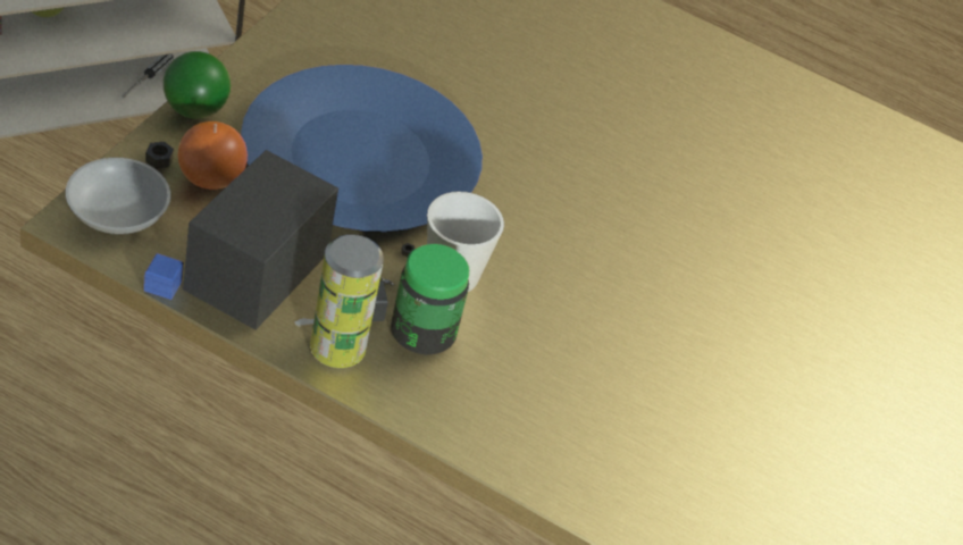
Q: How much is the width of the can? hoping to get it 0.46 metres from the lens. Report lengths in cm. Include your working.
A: Depth ~ 165.8 cm
Edges: (318, 296), (374, 307)
Size in the image = sqrt((374 - 318)**2 + (307 - 296)**2) = 57 px
Focal length ~ 1820 px
Physical size = depth * size in the image / focal length = 165.8 * 57 / 1820 = 5.2 cm
